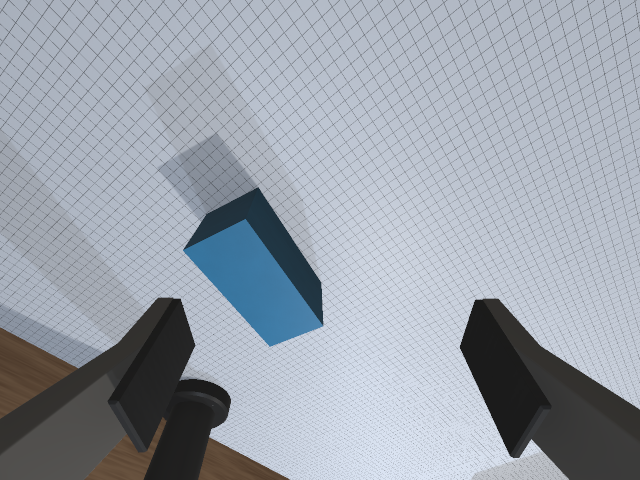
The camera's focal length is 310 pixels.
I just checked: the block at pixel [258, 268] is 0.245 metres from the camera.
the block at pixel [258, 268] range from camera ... 0.245 metres
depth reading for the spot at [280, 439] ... 0.502 metres
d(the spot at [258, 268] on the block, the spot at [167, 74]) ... 0.161 metres
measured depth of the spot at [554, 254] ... 0.323 metres
